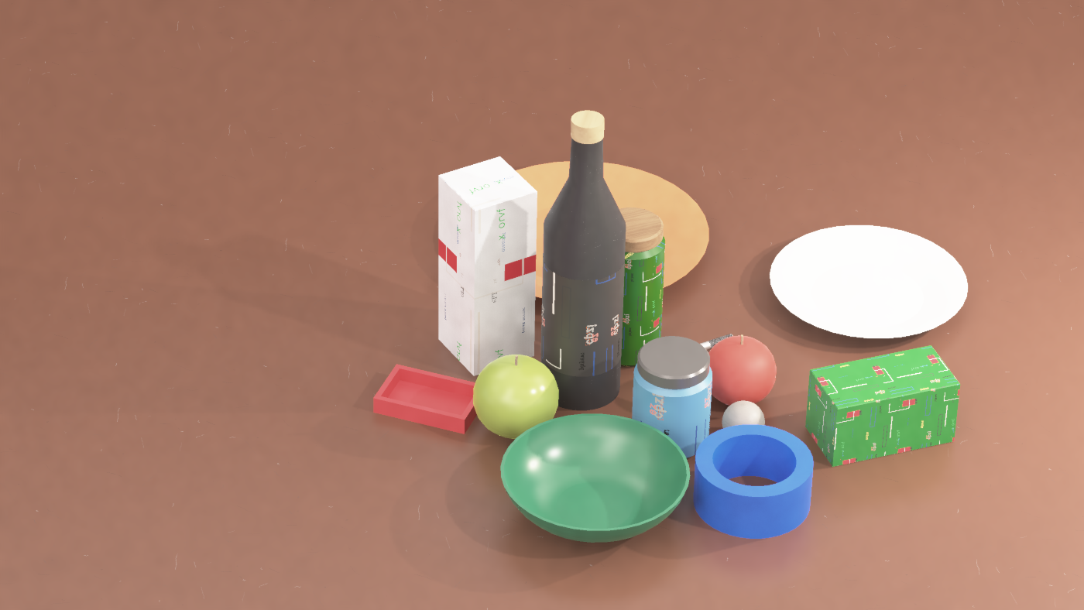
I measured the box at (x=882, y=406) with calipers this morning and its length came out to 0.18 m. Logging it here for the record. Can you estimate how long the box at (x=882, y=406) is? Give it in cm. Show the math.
Actual span = 18.0 cm, as given
No estimate is needed, so the answer is 18.0 cm.
